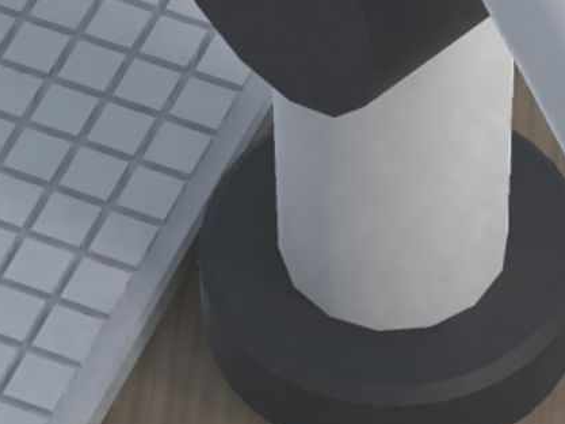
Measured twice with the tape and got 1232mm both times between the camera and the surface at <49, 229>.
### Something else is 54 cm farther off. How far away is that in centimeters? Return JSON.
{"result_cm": 177.2}

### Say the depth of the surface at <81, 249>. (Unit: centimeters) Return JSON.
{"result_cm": 123.1}

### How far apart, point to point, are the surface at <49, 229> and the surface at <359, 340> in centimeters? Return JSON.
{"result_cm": 10.9}

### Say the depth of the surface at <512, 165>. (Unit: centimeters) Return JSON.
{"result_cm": 122}

